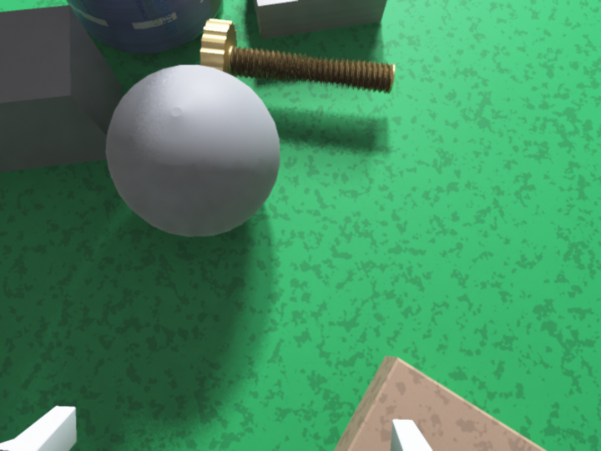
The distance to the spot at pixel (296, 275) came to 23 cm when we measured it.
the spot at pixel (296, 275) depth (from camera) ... 23 cm
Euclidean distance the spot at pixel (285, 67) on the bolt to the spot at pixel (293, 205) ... 7.3 cm
